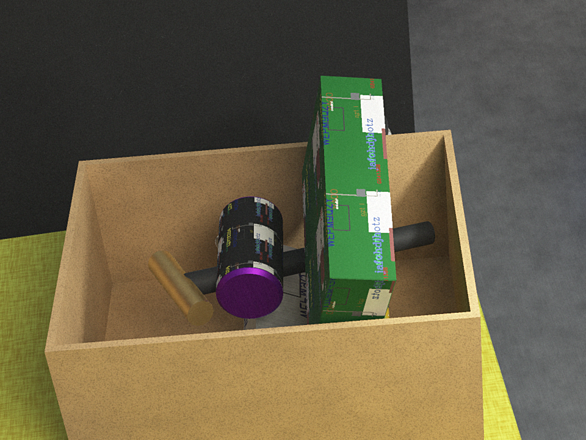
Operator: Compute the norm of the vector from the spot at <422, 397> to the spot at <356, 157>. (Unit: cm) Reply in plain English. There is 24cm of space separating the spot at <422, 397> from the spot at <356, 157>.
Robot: Straight line: 24cm.
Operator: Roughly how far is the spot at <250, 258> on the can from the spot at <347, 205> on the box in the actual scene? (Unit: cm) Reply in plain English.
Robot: 14cm
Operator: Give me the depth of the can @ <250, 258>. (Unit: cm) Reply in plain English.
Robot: Depth: 148cm.
